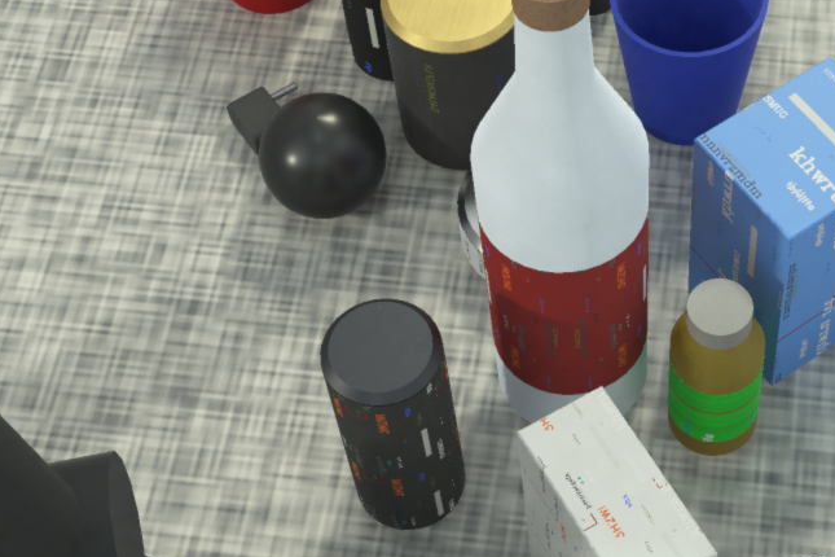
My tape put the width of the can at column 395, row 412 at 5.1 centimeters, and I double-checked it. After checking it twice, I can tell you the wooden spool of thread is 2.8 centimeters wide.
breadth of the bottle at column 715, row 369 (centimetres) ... 4.3
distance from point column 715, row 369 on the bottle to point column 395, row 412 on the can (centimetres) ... 15.2
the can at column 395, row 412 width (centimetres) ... 5.1
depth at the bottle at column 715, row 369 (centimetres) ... 85.9
